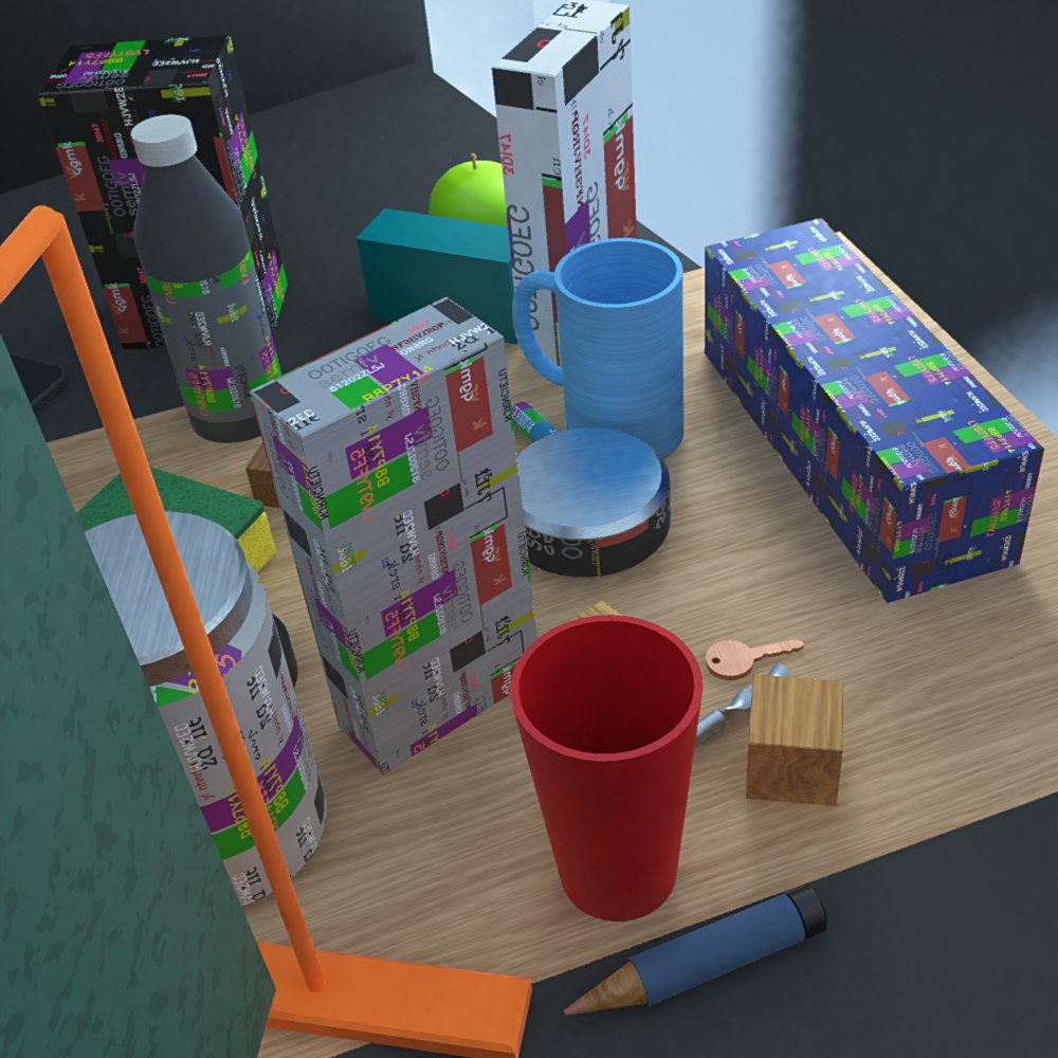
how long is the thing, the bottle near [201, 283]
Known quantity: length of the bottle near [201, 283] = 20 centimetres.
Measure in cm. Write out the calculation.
Actual size ≈ 20.0 cm (your figure)
So the length is 20.0 cm.
